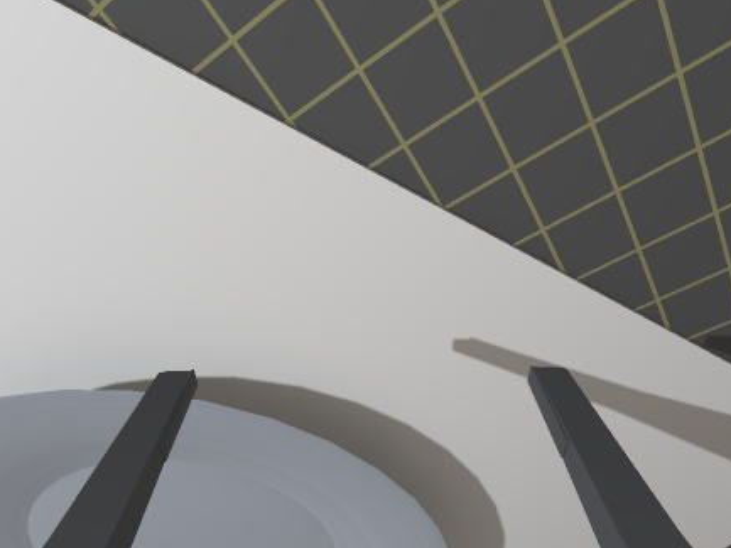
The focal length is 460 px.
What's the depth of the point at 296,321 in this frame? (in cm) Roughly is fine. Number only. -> 16
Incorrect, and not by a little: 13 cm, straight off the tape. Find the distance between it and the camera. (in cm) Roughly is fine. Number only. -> 13
